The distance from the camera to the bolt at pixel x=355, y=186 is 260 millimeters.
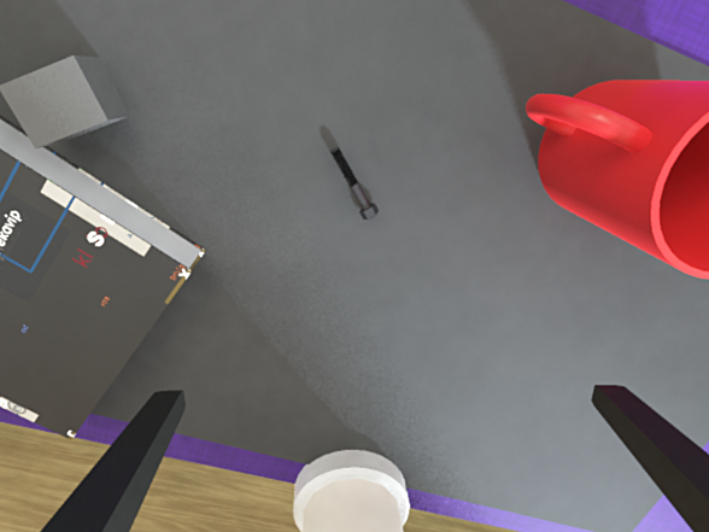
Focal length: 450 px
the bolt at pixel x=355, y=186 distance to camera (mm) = 260
